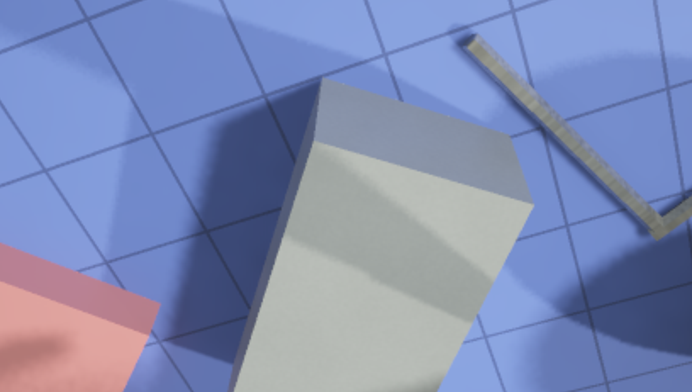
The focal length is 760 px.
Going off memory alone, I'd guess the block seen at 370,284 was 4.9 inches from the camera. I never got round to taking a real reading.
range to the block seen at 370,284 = 4.7 inches
